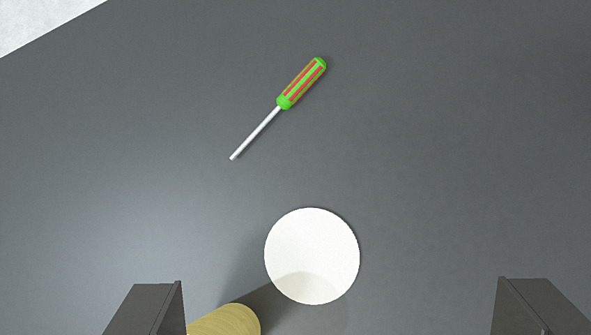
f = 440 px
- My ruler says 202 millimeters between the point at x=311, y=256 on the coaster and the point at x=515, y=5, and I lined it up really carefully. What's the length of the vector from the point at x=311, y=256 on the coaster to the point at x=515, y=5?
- 202 millimeters.
